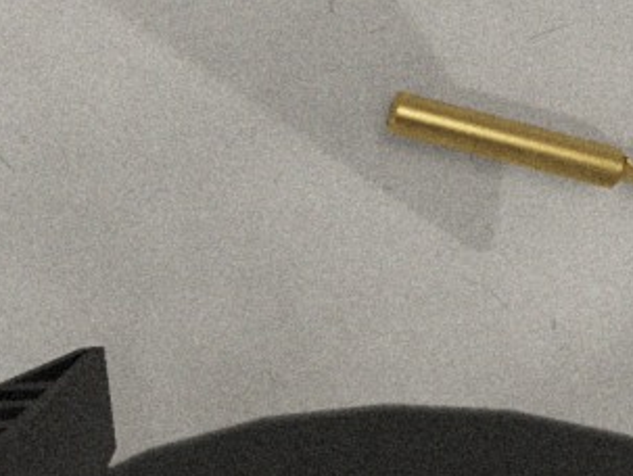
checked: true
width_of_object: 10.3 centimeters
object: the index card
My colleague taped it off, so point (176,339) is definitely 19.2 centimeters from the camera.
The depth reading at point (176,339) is 19.2 centimeters.
